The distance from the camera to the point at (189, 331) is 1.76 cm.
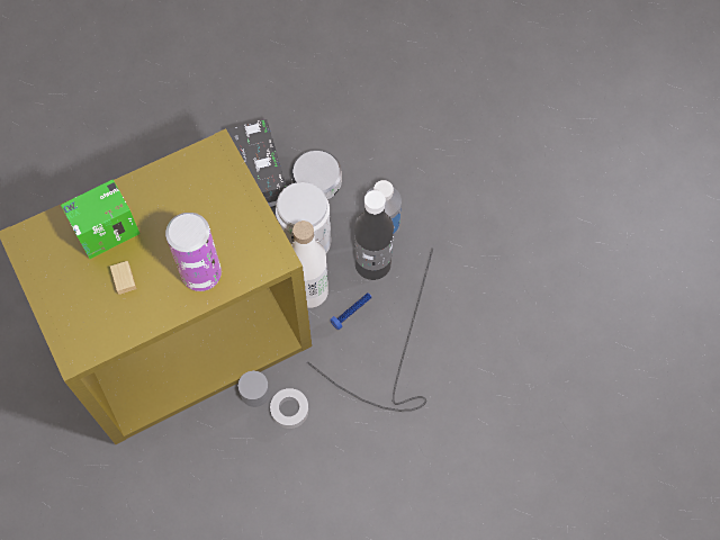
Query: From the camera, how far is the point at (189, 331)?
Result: About 1.76 metres, going by the photo. Is 1.76 cm a typo?
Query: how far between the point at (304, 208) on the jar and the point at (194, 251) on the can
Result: approx. 0.39 metres
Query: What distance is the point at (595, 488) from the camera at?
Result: approx. 1.68 metres
